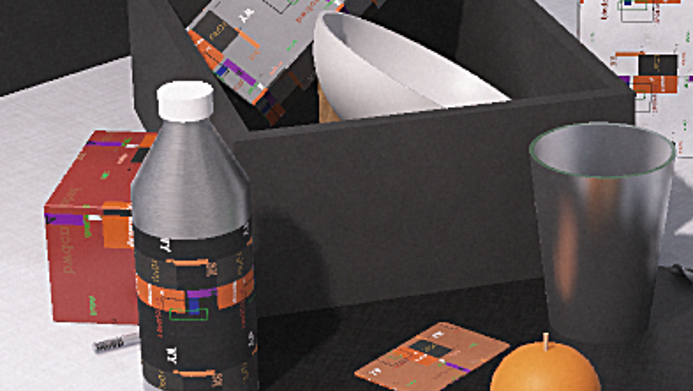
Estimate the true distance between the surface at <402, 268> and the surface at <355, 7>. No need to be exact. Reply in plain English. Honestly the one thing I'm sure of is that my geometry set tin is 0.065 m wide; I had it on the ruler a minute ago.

The surface at <402, 268> and the surface at <355, 7> are 0.3 m apart.

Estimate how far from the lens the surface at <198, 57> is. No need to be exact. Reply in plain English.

The range from the camera to the surface at <198, 57> is 1.5 m.

